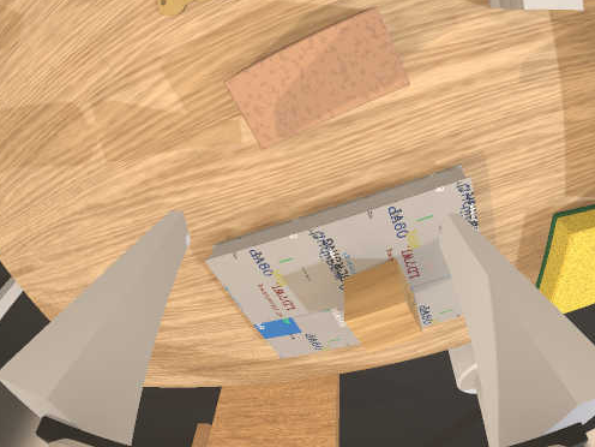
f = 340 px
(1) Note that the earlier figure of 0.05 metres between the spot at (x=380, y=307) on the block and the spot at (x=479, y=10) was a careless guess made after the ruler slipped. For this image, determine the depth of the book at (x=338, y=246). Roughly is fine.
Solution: 0.23 metres
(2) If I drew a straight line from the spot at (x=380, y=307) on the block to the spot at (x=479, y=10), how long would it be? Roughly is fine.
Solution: 0.19 metres
